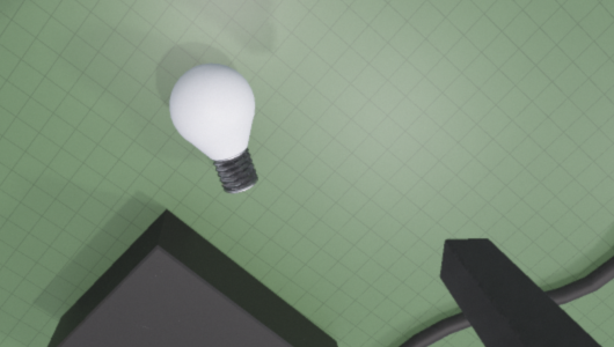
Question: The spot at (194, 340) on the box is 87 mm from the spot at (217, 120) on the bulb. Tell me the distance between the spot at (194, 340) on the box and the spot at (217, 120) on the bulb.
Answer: 87 mm

